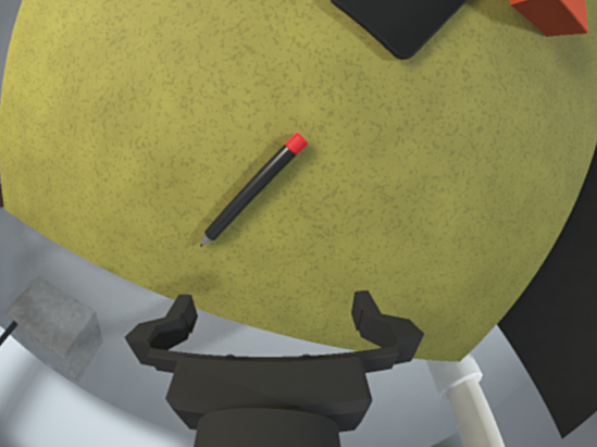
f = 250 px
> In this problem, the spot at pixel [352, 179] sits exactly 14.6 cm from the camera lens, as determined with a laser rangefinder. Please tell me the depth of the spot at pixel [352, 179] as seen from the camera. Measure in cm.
14.6 cm
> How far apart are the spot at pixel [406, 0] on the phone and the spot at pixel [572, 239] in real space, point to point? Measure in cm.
approximately 49.1 cm
